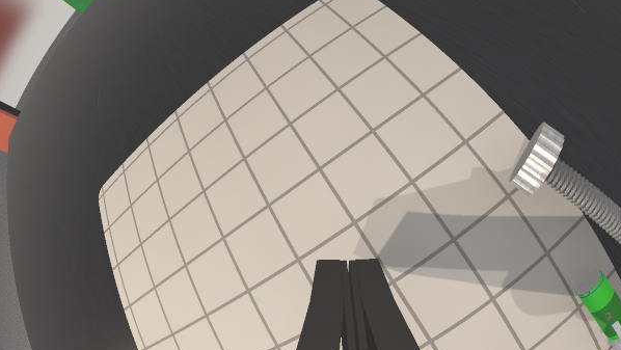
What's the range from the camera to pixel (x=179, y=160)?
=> 18cm
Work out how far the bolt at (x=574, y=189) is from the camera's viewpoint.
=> 8.5cm
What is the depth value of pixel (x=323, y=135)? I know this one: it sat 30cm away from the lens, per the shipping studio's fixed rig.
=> 30cm
